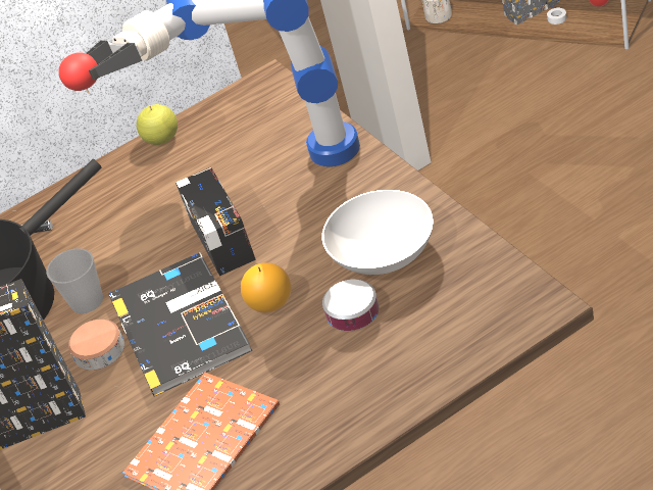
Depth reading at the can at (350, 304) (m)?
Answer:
2.09
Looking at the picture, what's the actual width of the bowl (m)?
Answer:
0.18
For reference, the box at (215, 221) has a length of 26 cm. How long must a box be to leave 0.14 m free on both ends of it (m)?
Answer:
0.54
